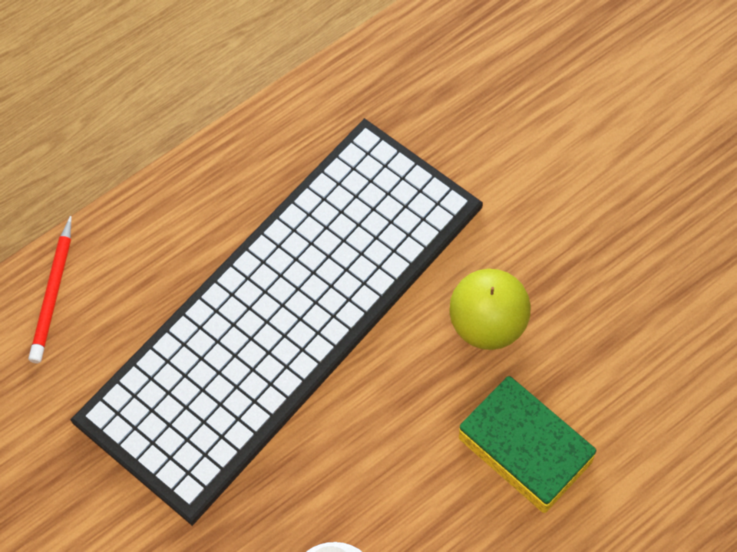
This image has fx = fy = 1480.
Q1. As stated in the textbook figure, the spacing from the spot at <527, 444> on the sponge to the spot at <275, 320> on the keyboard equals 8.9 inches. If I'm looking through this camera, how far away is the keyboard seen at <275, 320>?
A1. 47 inches from the camera.

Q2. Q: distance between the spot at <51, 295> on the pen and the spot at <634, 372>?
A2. Straight line: 18.9 inches.

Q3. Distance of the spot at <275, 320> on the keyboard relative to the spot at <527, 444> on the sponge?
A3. Straight line: 8.9 inches.

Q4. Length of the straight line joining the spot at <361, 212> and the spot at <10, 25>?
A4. Straight line: 50.3 inches.

